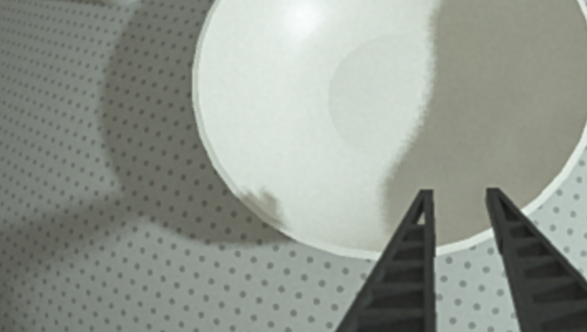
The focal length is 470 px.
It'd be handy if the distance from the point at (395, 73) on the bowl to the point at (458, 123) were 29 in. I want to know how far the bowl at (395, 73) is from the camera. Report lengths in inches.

9.5

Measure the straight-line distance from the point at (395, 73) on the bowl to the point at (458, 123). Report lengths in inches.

1.7

